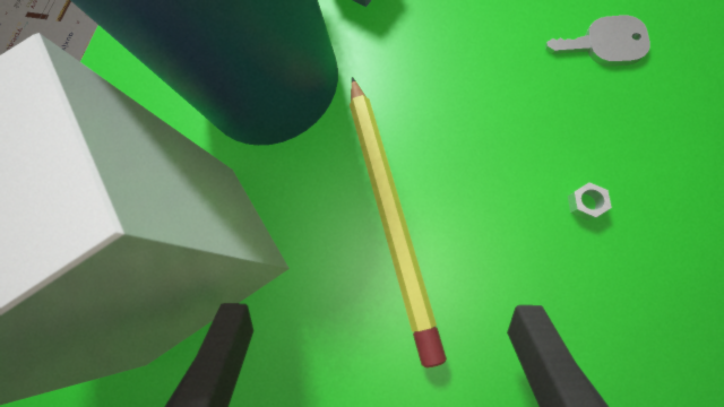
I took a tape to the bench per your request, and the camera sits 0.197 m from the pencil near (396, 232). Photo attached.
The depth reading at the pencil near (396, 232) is 0.197 m.
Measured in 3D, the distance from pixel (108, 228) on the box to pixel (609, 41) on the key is 0.284 m.
